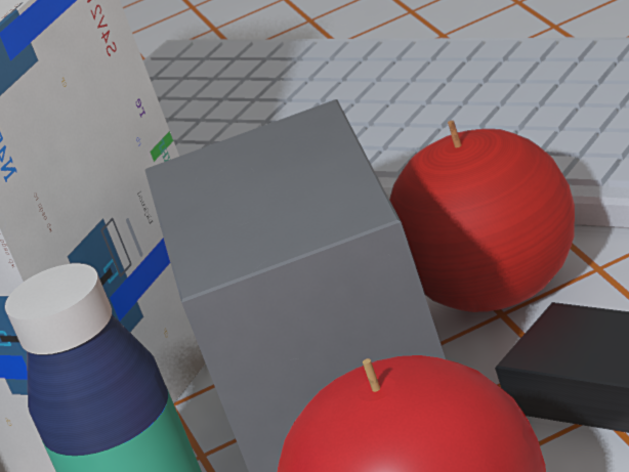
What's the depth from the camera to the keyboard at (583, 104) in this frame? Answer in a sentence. The distance between the lens and the keyboard at (583, 104) is 85.8 cm.
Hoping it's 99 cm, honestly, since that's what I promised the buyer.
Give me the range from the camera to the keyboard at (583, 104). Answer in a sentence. The distance from the camera to the keyboard at (583, 104) is 85.8 cm.
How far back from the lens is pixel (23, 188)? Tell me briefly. The camera sees pixel (23, 188) at a depth of 70.6 cm.
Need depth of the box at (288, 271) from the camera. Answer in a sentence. The range from the camera to the box at (288, 271) is 65.3 cm.
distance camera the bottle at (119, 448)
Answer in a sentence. Measured from the camera, the bottle at (119, 448) is 63.6 cm away.
